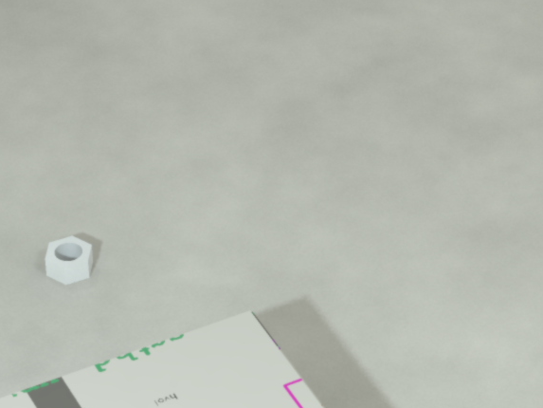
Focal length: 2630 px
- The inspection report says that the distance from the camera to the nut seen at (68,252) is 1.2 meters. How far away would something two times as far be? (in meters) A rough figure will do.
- 2.4 meters
